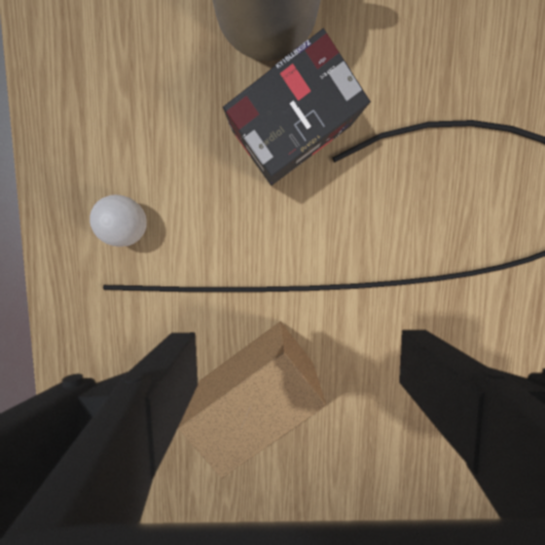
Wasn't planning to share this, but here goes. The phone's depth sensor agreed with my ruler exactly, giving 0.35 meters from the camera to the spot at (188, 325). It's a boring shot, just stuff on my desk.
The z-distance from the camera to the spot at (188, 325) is 0.35 meters.
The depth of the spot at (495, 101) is 0.32 meters.
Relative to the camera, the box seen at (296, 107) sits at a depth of 0.26 meters.
